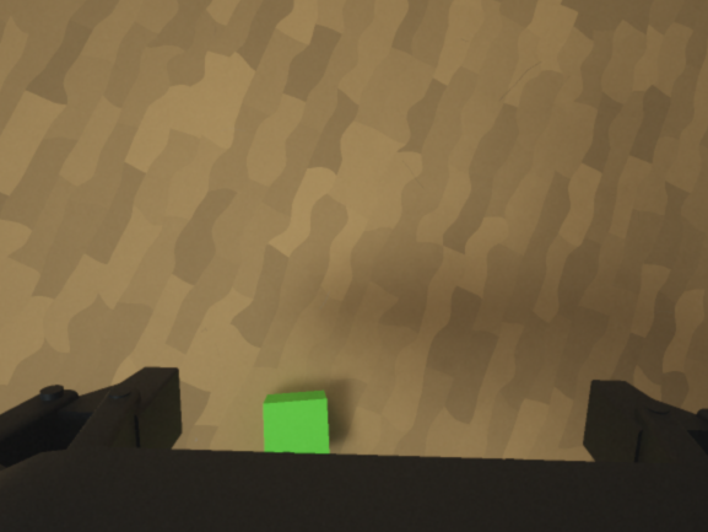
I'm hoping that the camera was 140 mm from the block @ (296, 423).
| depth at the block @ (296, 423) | 225 mm |
